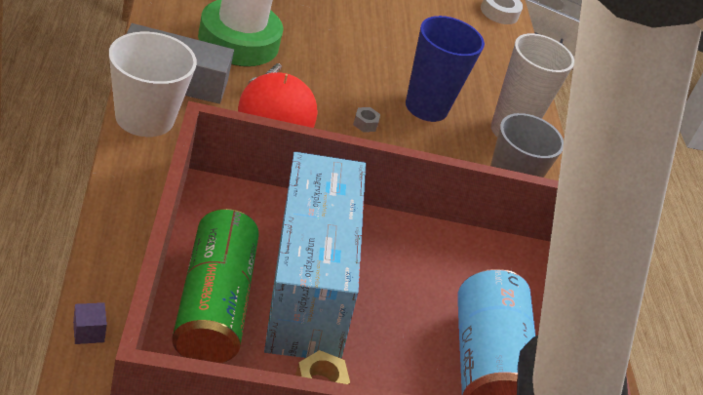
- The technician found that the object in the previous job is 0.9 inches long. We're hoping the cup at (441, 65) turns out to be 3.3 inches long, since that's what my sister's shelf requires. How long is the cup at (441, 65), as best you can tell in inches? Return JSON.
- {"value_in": 4.6}
